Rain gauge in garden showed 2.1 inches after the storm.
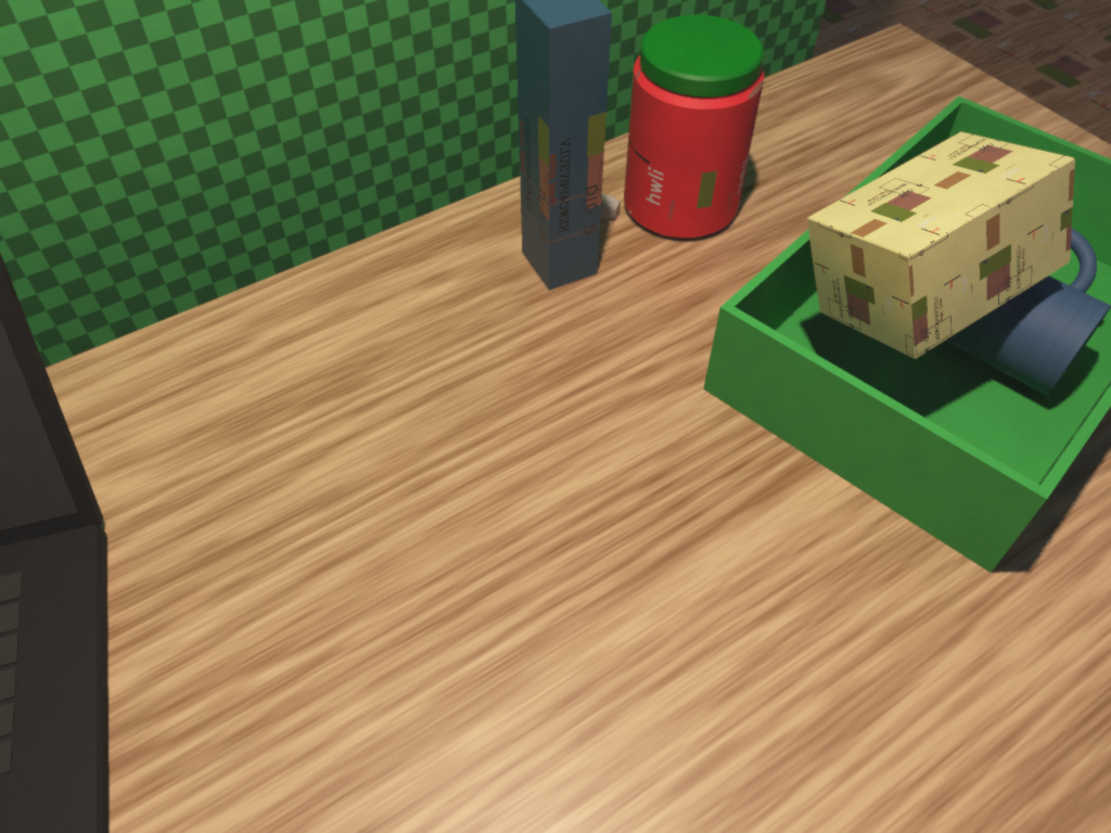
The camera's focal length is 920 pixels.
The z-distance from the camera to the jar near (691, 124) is 24 inches.
